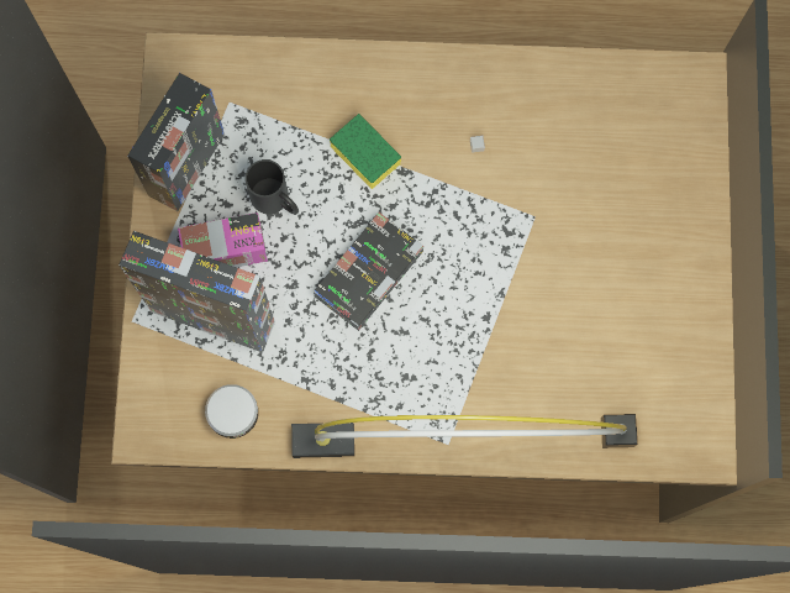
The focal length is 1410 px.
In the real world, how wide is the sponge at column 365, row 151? 0.07 m
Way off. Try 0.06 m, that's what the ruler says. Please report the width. 0.06 m
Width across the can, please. 0.07 m
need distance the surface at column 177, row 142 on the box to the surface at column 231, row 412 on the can 0.36 m
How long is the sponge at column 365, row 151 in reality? 0.09 m
